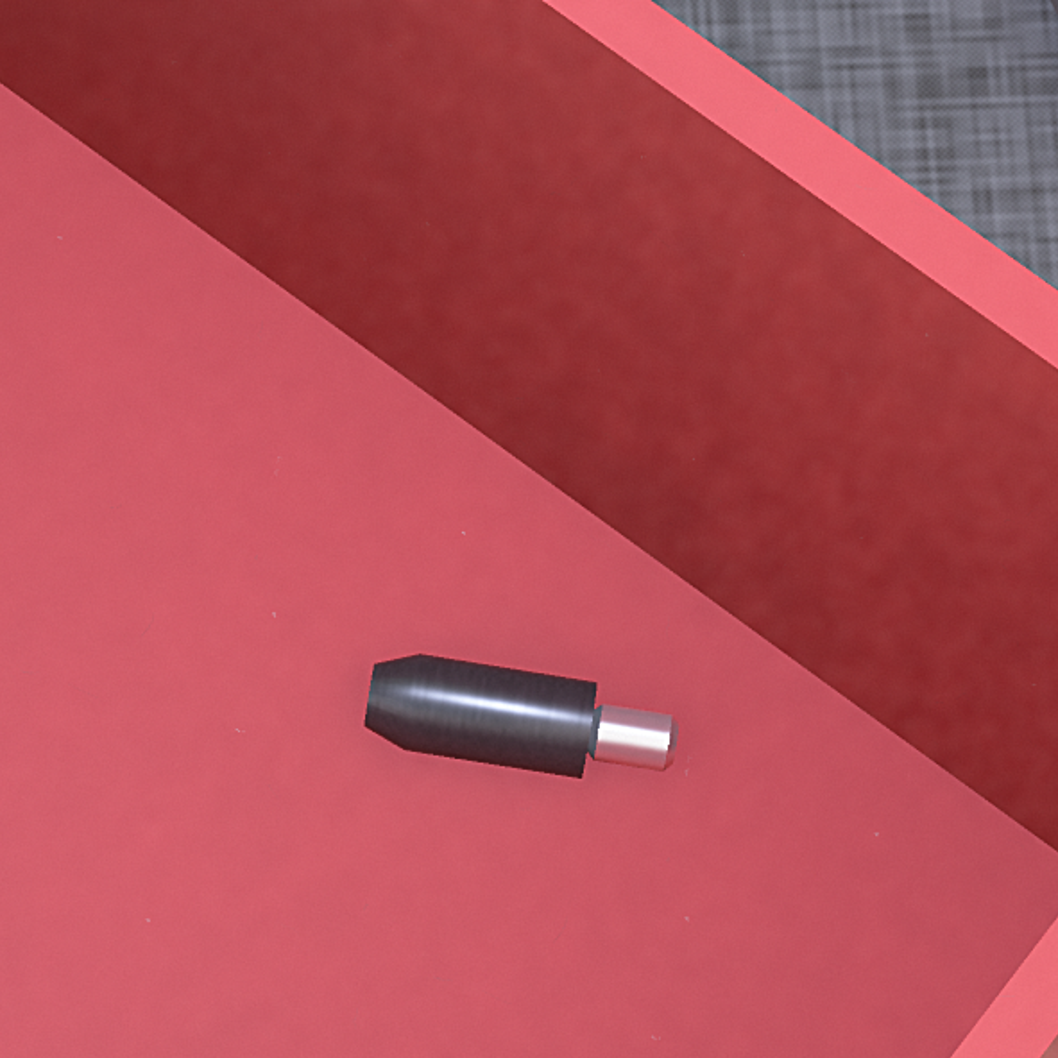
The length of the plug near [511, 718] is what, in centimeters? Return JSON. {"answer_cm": 4.9}
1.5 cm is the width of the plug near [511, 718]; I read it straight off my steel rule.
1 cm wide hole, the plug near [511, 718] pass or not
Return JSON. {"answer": false}
